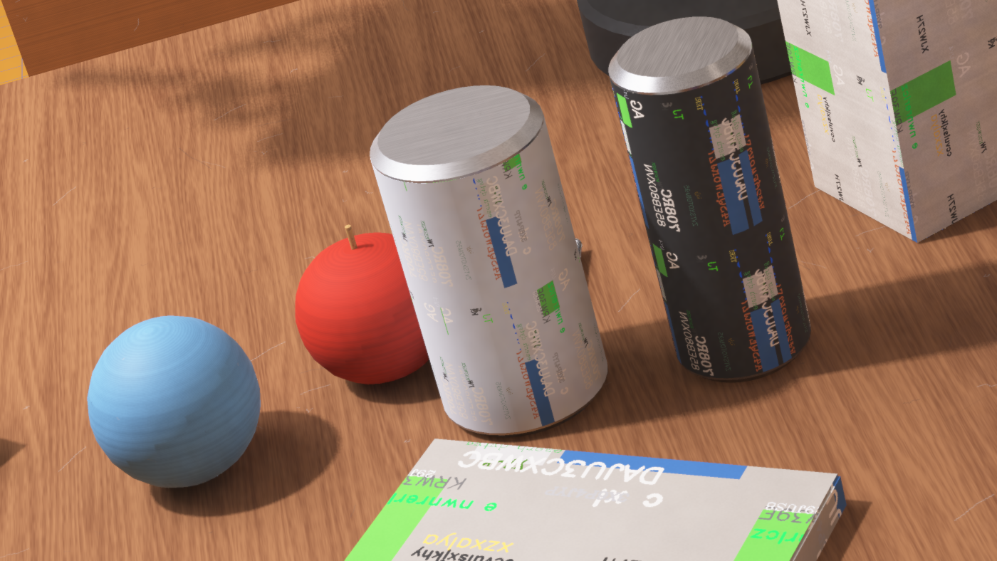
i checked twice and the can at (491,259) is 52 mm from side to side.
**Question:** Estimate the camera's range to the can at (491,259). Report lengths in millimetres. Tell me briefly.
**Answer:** The camera is 800 mm from the can at (491,259).

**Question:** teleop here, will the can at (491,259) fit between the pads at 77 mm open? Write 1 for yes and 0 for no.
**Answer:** 1

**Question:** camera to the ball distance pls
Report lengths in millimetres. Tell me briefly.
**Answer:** 822 mm from the camera.

